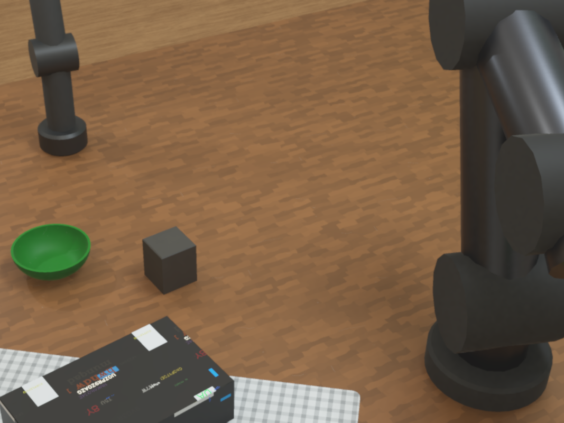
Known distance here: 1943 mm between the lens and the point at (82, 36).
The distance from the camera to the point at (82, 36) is 1943 mm.
